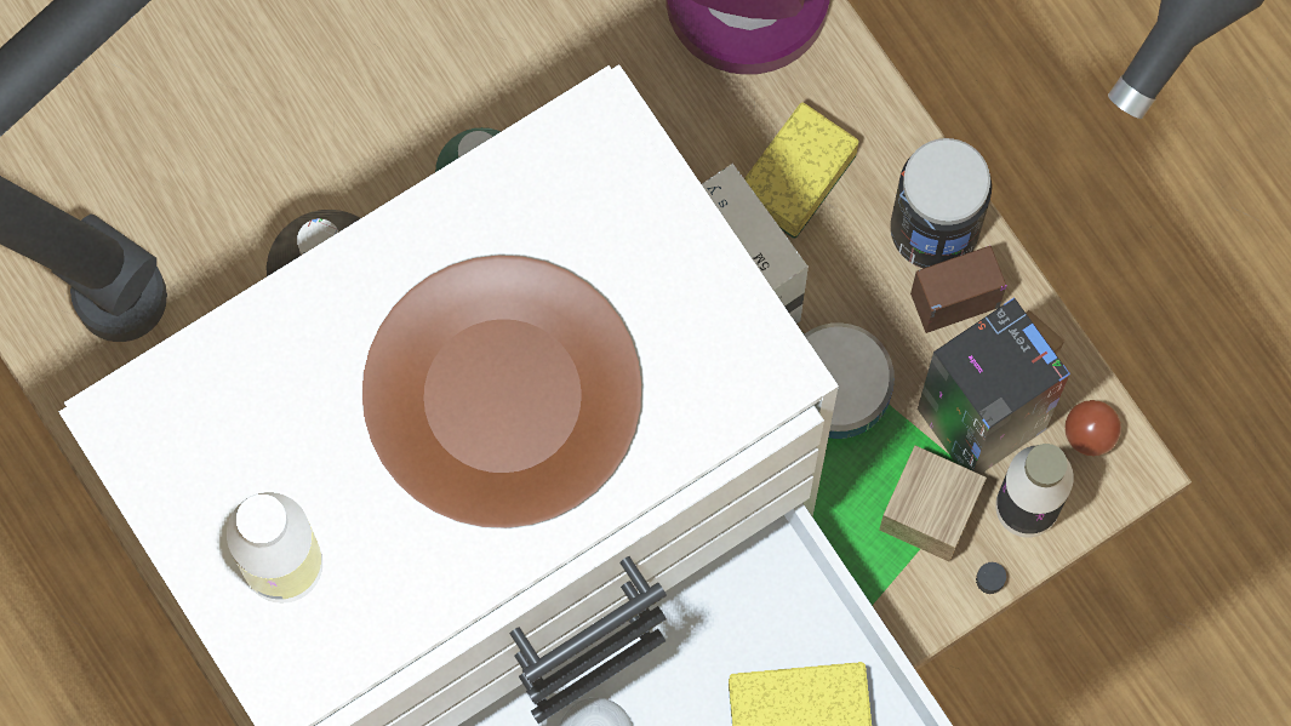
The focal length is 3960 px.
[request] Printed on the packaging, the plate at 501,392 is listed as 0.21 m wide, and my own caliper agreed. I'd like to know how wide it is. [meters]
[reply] 0.21 m
